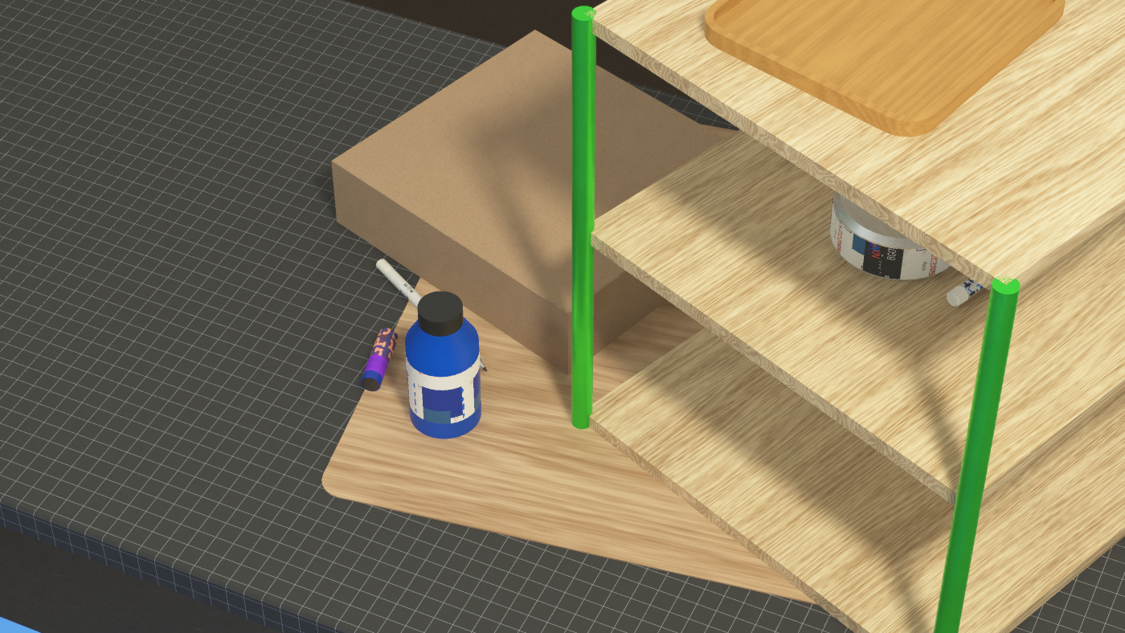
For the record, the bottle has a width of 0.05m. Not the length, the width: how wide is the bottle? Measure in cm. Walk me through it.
True size = 5.0 cm (from the question)
So the width is 5.0 cm.
